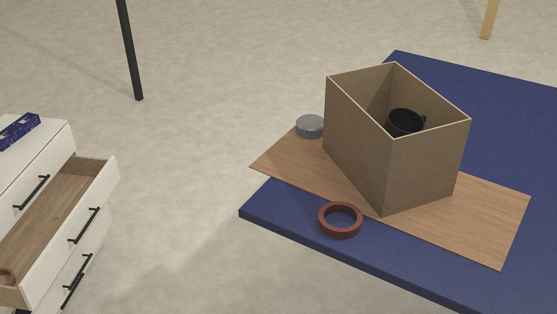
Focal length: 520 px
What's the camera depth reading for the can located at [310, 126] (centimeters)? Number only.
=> 143.1
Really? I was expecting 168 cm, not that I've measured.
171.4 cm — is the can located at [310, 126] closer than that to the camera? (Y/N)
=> Y.
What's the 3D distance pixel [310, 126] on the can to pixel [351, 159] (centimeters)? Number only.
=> 21.6
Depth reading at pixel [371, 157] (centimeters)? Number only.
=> 116.3
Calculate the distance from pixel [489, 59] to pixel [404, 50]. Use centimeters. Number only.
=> 58.7
